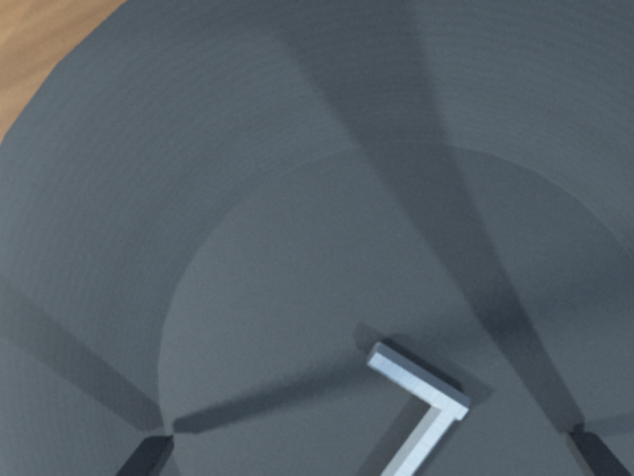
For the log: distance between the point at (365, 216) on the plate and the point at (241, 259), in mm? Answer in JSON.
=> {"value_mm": 35}
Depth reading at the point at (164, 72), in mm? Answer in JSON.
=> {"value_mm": 144}
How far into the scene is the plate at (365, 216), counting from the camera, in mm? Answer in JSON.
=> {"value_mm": 156}
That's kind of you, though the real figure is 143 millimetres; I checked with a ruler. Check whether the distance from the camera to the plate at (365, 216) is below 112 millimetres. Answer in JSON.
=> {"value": false}
